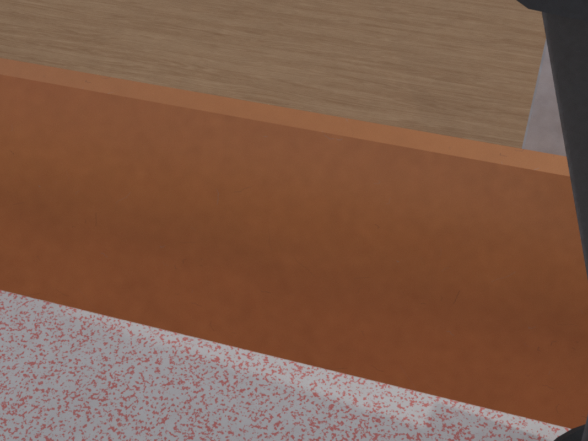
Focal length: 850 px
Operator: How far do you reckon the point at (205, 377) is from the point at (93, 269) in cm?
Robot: roughly 23 cm
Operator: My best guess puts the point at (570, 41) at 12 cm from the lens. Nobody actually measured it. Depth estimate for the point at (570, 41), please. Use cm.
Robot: roughly 26.7 cm
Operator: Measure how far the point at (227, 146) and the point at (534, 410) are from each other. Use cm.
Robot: roughly 33.3 cm
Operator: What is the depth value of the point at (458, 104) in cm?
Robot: roughly 226.9 cm
